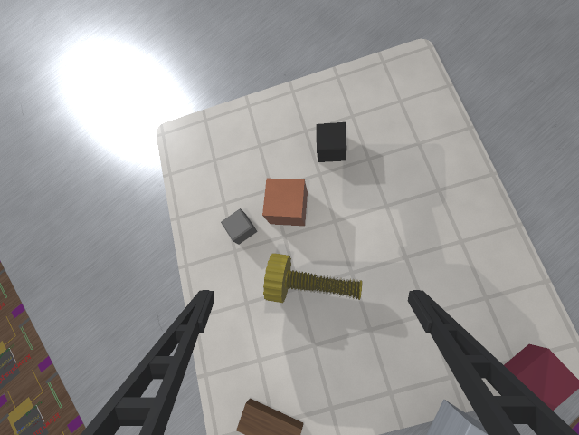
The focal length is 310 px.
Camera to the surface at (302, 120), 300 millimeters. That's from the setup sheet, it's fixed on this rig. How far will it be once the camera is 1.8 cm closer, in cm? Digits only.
28.2

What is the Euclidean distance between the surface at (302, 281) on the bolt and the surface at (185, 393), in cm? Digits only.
13.6

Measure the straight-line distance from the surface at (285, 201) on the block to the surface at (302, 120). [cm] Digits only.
9.7

